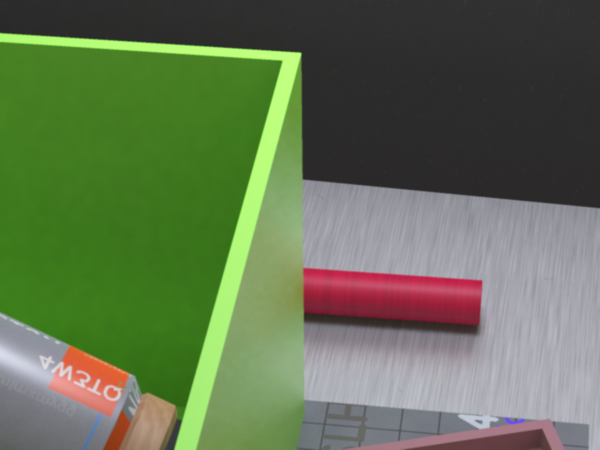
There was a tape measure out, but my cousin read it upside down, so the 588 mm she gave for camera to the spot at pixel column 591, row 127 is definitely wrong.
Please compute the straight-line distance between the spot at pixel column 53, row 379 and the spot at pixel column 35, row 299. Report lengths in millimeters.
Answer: 294 mm
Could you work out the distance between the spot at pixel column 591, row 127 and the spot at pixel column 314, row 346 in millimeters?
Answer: 329 mm
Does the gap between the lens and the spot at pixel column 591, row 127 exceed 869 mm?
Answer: yes
